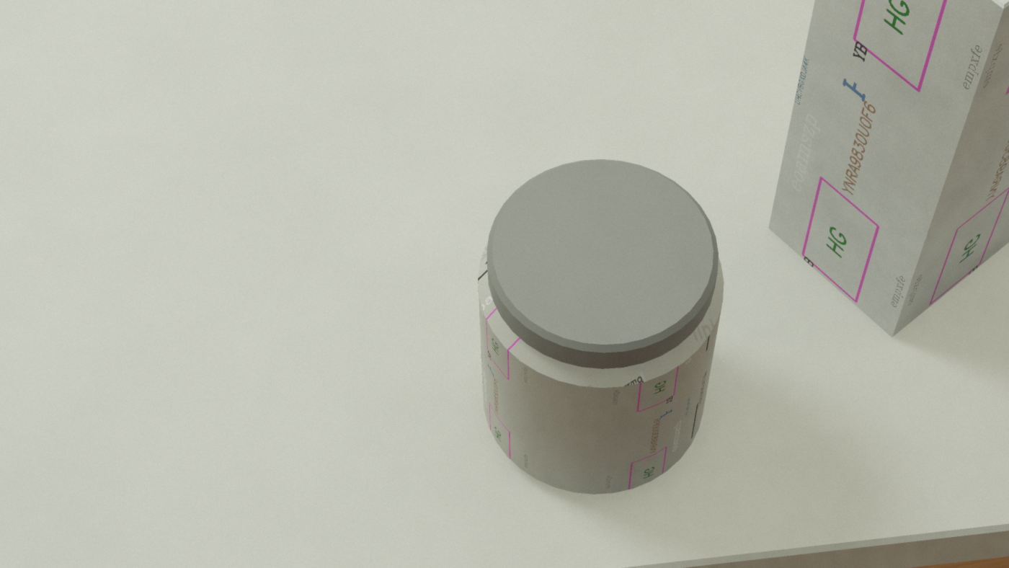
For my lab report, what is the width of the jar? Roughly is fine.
8 cm.
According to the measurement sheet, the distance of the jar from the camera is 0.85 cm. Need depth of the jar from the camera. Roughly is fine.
Roughly 60 cm. The 0.85 cm figure must have the wrong number or unit.
